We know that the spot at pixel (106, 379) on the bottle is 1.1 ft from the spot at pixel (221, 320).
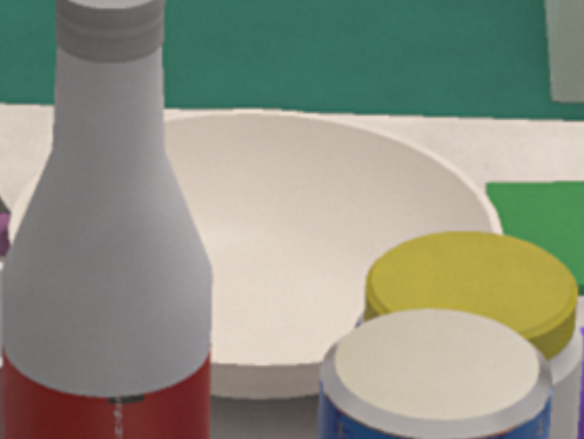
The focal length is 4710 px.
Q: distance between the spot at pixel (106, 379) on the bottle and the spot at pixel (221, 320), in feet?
1.1 ft

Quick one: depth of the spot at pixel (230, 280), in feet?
Approx. 7 ft

